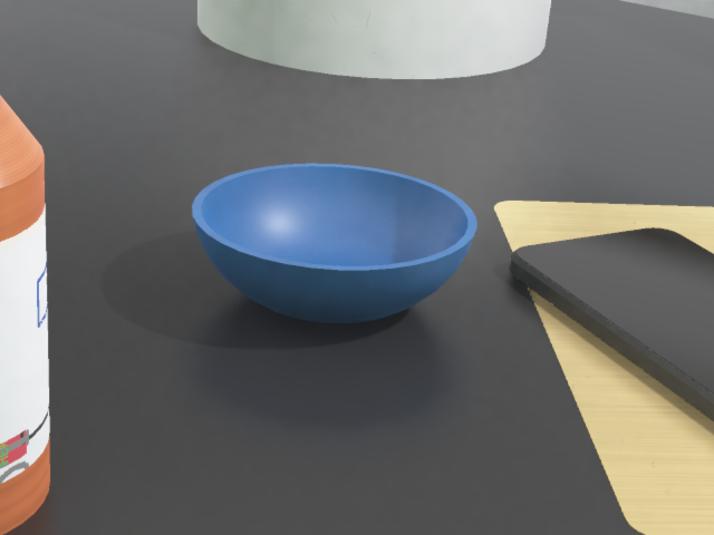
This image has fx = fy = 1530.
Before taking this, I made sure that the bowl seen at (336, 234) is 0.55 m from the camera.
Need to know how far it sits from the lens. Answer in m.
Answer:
0.55 m
